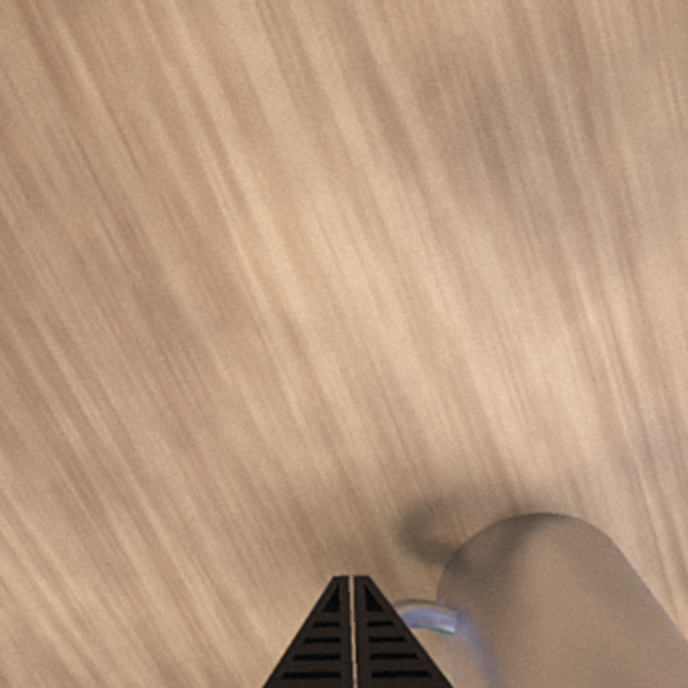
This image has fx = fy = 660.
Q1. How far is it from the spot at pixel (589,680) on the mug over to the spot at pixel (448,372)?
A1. 0.099 m

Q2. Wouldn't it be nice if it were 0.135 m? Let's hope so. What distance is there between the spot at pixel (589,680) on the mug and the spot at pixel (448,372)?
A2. 0.099 m

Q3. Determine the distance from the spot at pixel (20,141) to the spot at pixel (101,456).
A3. 0.105 m

